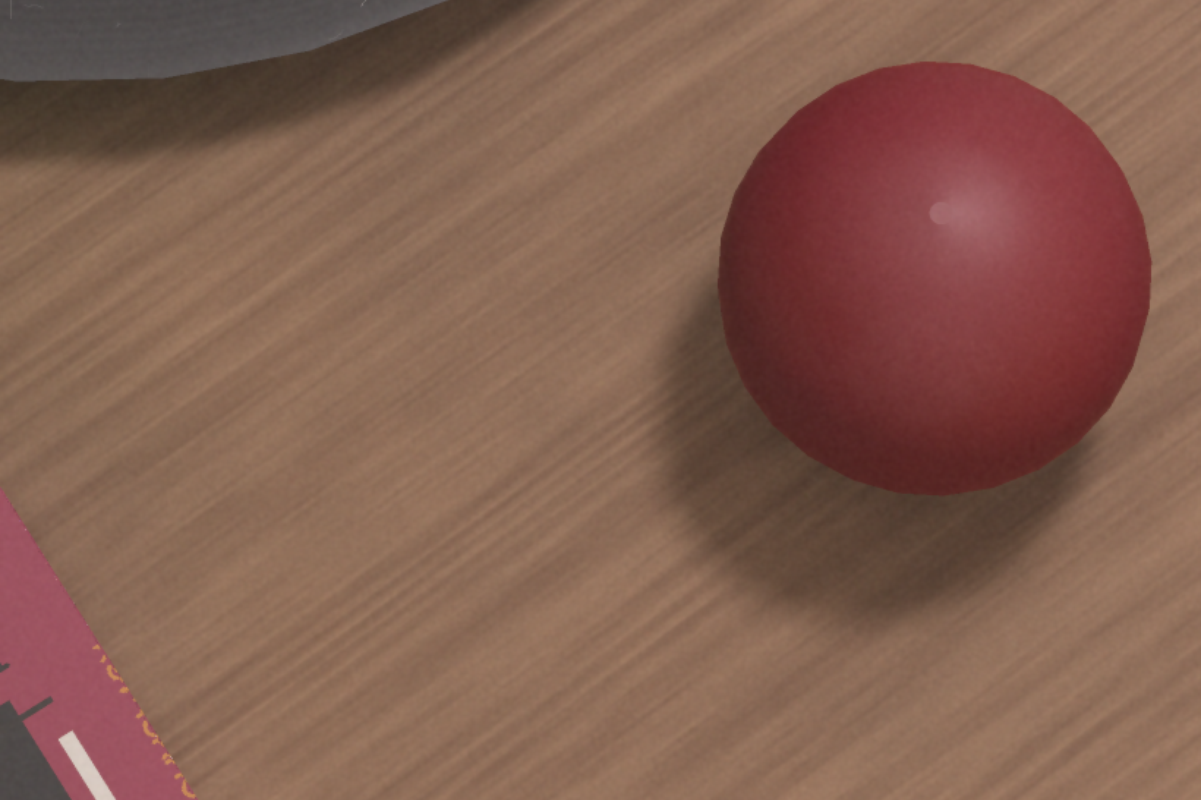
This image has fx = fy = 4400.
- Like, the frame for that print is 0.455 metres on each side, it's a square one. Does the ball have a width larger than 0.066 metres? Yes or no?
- No.
